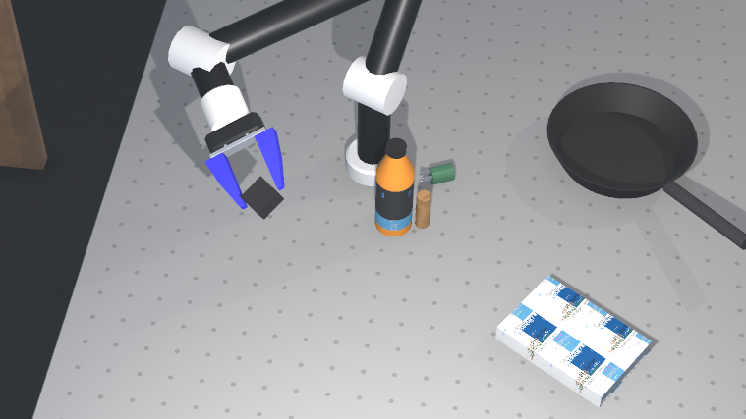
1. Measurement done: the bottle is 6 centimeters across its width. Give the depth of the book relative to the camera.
Depth: 219 centimeters.
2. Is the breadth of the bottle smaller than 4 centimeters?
No
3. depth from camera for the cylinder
The camera is 234 centimeters from the cylinder.
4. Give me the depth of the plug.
The depth is 242 centimeters.
